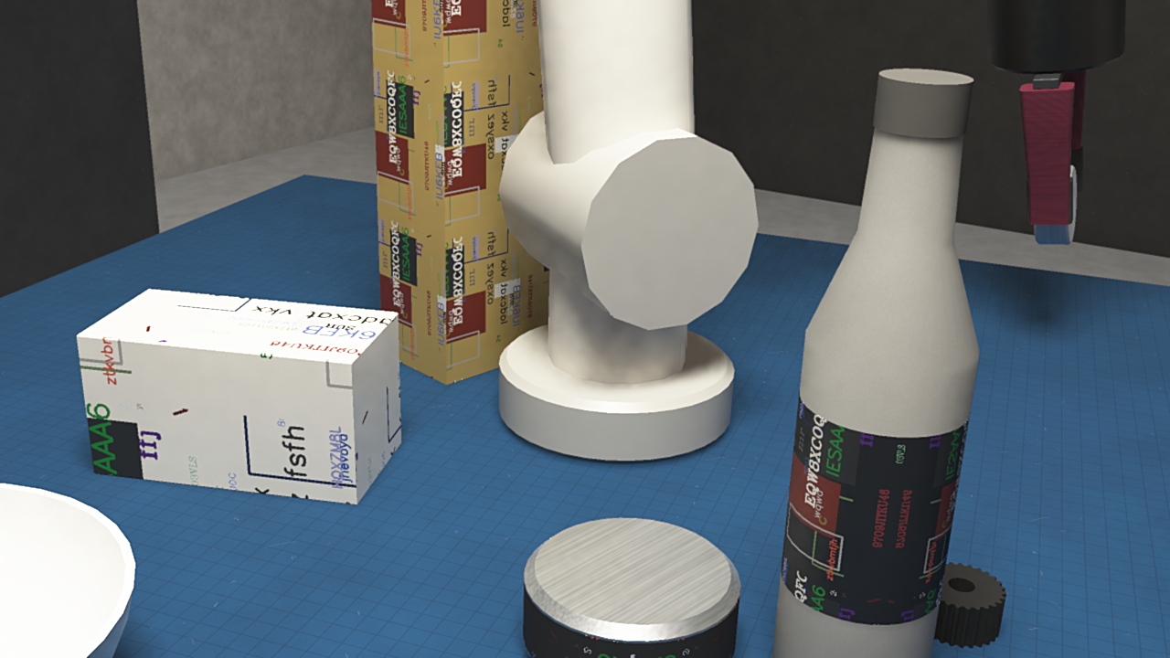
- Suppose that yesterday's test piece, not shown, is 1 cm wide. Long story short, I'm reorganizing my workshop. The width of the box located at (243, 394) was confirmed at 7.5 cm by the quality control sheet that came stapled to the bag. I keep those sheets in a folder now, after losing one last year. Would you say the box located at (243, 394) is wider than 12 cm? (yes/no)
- no
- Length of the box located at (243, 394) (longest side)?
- 11.8 cm
